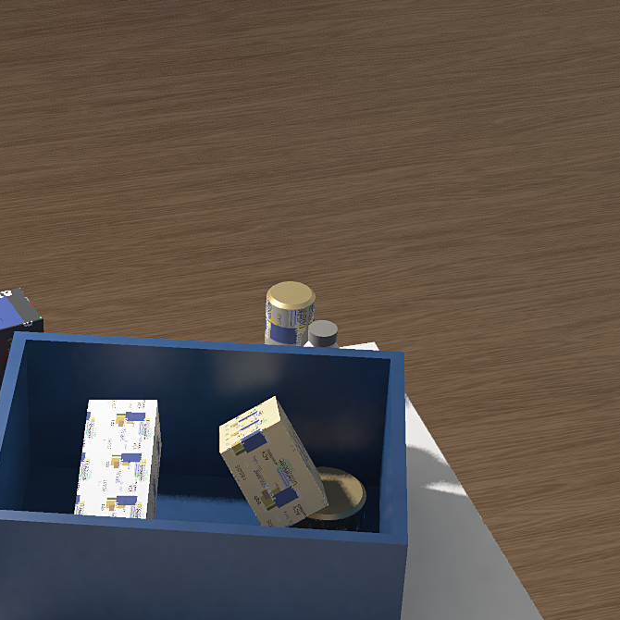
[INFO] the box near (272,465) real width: 0.07 meters
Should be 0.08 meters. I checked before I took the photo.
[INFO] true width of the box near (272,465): 0.08 meters
